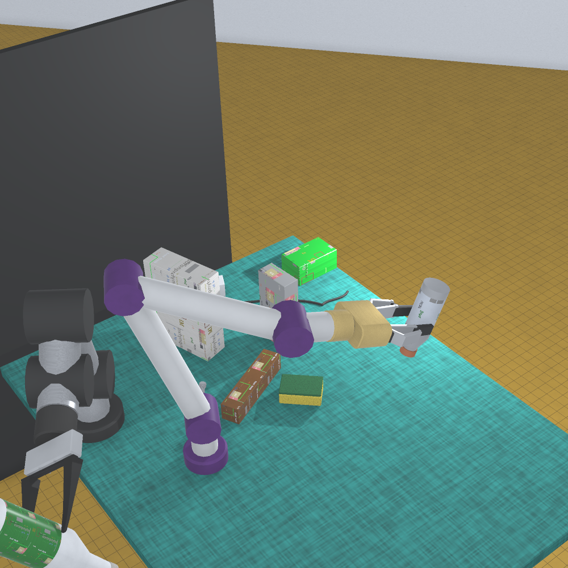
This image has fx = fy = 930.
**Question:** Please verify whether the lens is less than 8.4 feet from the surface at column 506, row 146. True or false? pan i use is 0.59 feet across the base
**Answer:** False

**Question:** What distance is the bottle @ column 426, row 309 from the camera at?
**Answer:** Seen from the camera, the bottle @ column 426, row 309 lies at a depth of 5.4 feet.

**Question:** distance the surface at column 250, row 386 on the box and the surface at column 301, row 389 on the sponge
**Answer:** Straight-line distance, the surface at column 250, row 386 on the box to the surface at column 301, row 389 on the sponge: 0.3 feet.

